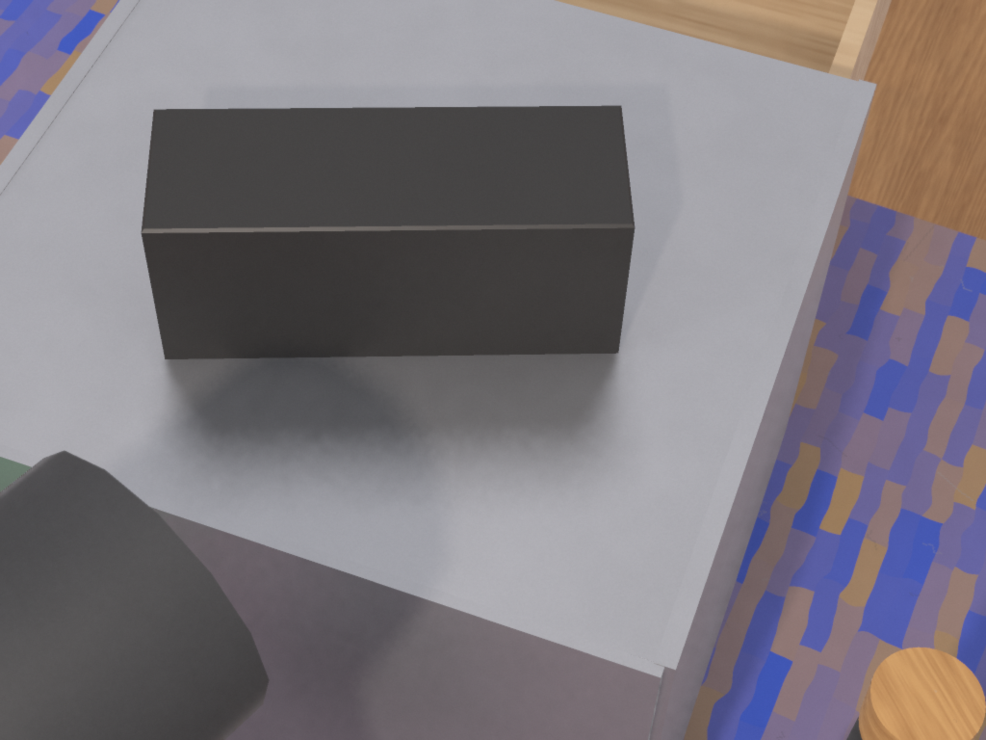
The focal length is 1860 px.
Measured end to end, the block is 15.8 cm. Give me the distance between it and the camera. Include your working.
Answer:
Physical size = 15.8 cm (from the question)
Endpoints: (141, 234), (634, 229)
Apparent size = sqrt((634 - 141)^2 + (234 - 229)^2) = 493 px
Distance from the camera = focal length * physical size / apparent size = 1860 * 15.8 / 493 = 59.6 cm
